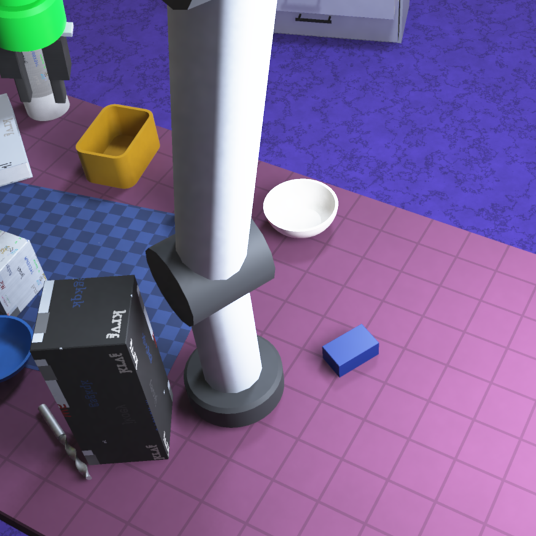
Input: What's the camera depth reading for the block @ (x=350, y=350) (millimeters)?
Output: About 872 millimeters
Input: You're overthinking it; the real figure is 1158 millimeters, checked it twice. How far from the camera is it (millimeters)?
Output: 1158 millimeters
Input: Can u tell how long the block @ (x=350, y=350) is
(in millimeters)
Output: About 74 millimeters
